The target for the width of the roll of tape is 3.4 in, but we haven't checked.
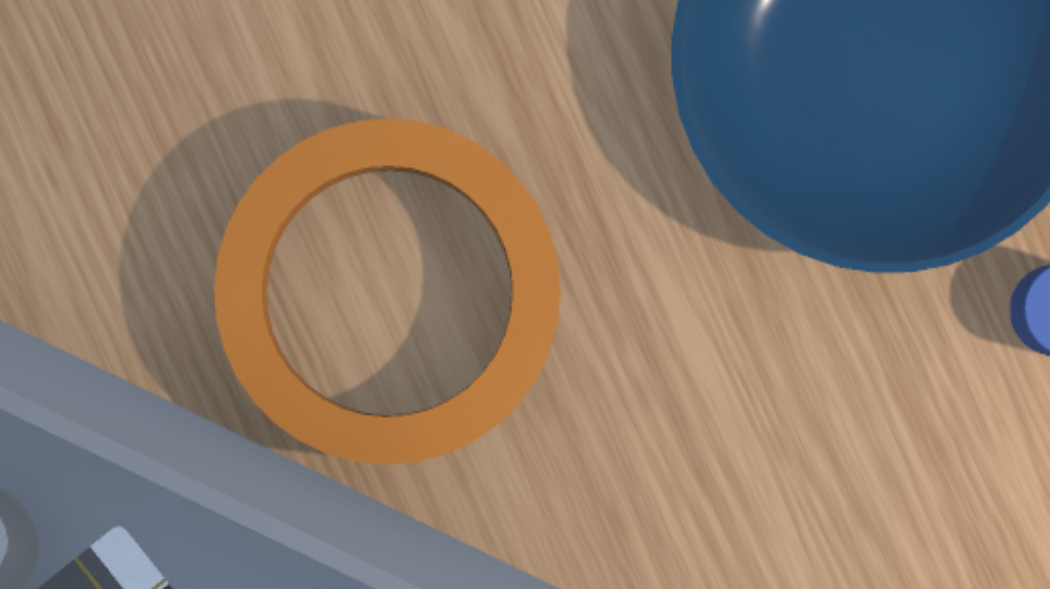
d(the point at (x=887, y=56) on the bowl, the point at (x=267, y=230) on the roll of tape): 7.9 in
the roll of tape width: 4.1 in
